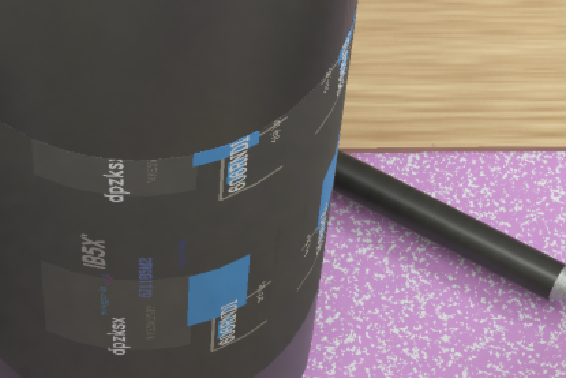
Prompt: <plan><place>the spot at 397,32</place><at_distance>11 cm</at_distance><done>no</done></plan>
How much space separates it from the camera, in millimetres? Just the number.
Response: 664

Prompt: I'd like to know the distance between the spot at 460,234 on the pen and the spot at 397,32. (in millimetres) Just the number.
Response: 69

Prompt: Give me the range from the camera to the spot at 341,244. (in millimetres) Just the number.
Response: 635

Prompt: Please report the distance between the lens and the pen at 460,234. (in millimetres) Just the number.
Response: 624

